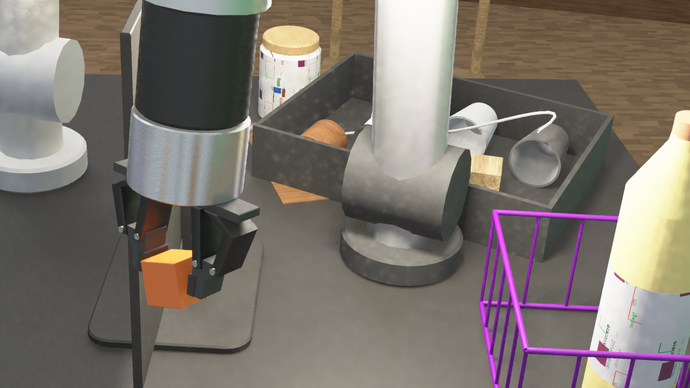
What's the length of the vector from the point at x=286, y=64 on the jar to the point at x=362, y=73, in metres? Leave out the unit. 0.167
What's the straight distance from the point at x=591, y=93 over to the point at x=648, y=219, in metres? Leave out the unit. 3.148
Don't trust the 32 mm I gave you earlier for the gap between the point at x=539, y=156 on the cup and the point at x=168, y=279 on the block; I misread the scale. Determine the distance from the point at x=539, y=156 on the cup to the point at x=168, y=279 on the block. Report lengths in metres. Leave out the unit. 0.892
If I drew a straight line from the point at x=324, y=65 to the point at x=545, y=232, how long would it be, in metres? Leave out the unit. 1.699
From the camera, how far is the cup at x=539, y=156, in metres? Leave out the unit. 1.528
